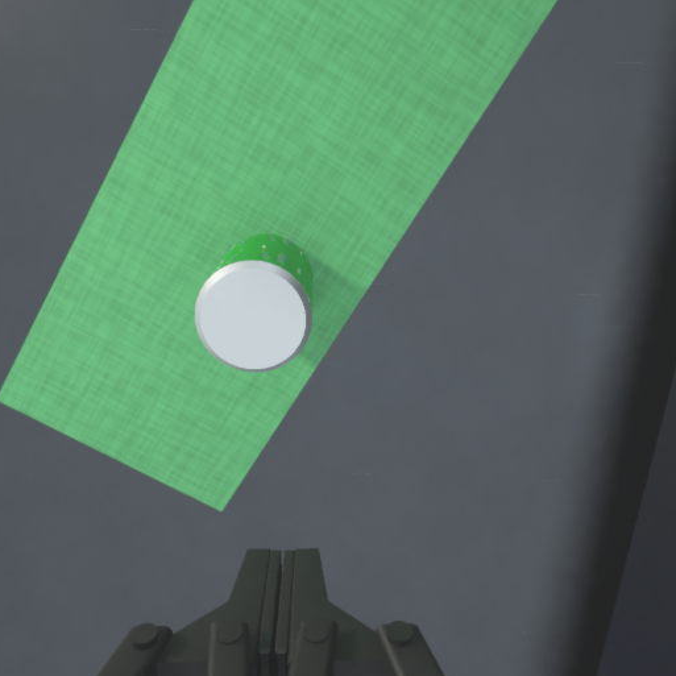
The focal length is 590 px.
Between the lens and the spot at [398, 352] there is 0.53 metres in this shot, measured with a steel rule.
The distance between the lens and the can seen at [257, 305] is 0.389 metres.
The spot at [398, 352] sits 0.53 metres from the camera.
